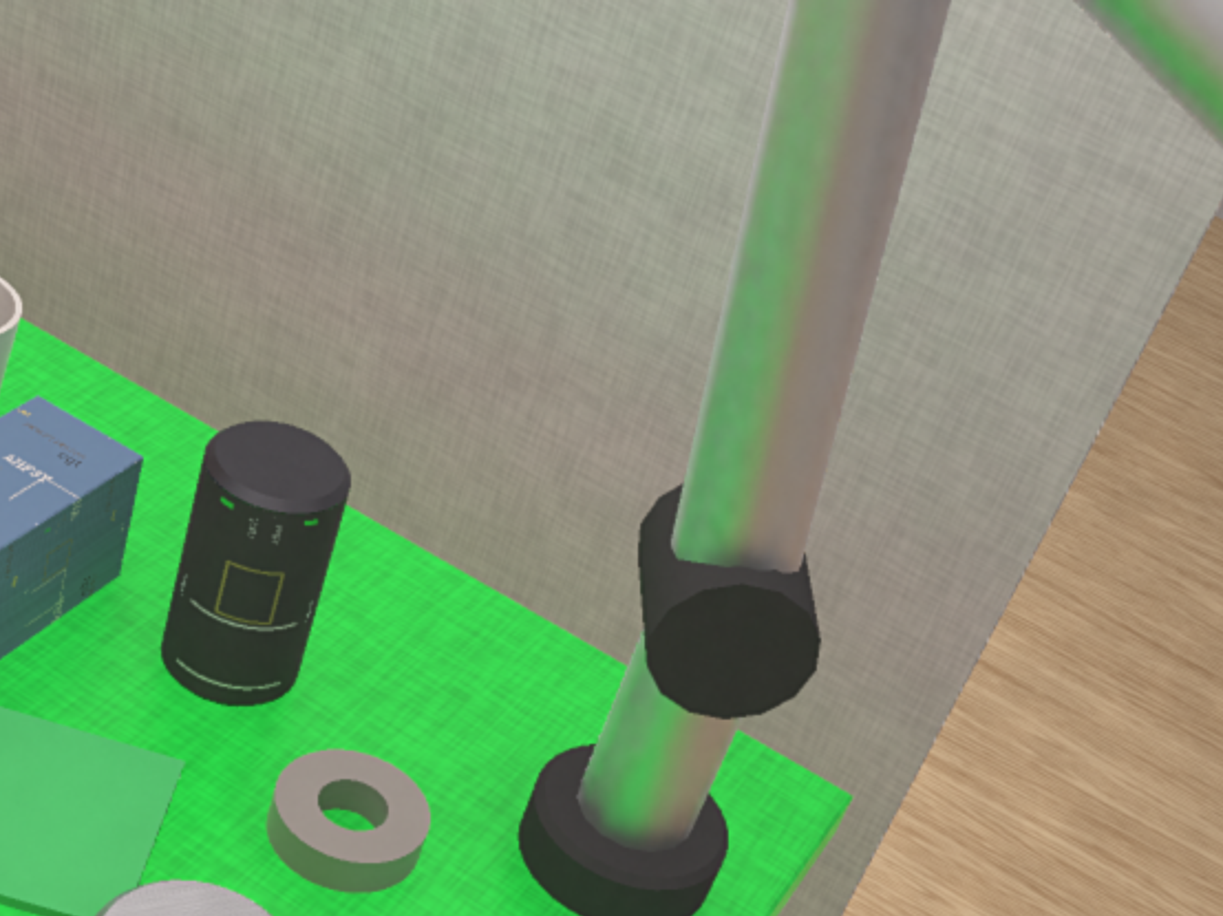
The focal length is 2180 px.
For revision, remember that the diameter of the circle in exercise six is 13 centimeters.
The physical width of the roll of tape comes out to 7 centimeters.
